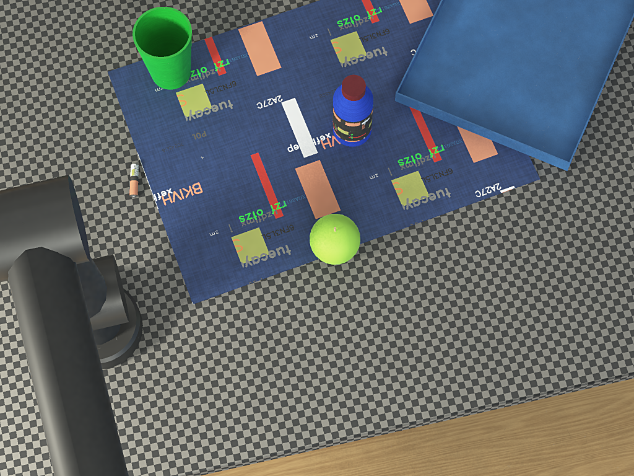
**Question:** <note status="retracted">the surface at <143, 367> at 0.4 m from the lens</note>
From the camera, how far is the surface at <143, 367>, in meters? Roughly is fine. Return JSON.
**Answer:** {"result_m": 1.8}

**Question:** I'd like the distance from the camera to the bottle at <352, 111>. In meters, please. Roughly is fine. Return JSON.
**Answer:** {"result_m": 1.8}

